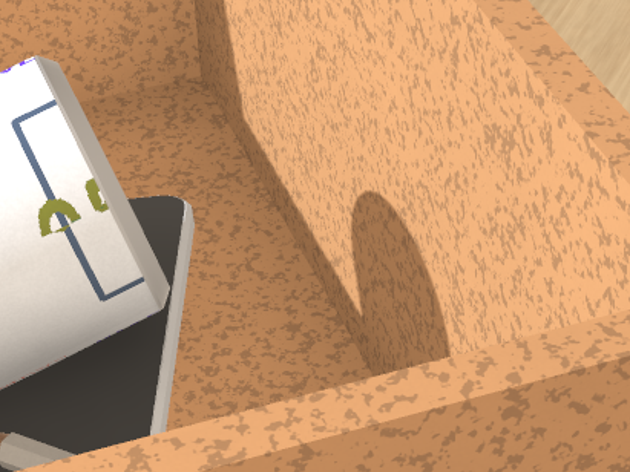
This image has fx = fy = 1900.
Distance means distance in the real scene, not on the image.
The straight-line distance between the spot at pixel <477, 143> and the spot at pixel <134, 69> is 283 mm.
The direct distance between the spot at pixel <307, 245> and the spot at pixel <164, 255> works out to 78 mm.
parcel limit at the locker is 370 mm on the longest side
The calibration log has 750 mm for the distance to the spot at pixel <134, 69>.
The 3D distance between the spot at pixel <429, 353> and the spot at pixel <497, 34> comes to 137 mm.
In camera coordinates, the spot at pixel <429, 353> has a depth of 549 mm.
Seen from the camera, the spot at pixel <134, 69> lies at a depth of 750 mm.
